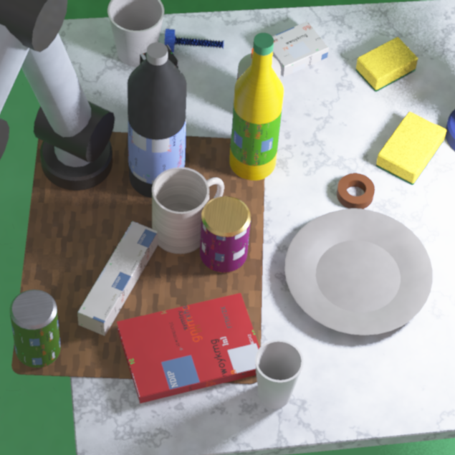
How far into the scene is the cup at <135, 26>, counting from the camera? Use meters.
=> About 2.66 meters.
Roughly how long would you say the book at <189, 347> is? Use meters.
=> About 0.19 meters.
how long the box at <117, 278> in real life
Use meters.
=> About 0.19 meters.
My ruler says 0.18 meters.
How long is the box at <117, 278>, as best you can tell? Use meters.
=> 0.18 meters.
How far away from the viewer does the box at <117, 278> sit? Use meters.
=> About 2.28 meters.
